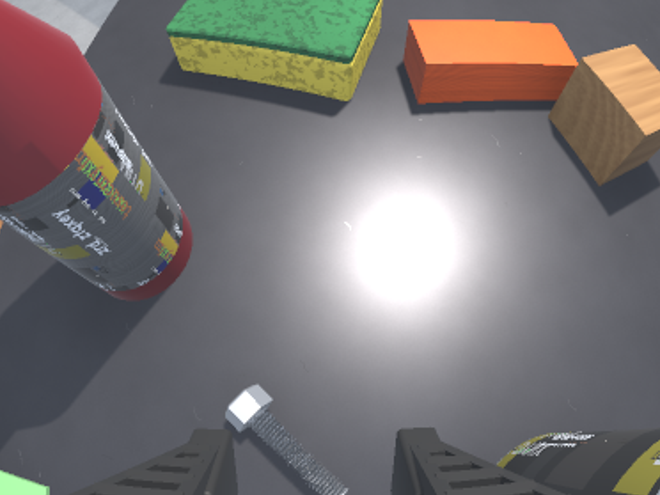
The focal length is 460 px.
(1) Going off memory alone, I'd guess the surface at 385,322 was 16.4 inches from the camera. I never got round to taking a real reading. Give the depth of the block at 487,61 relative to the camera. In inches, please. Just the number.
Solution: 8
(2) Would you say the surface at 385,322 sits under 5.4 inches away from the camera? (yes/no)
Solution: no
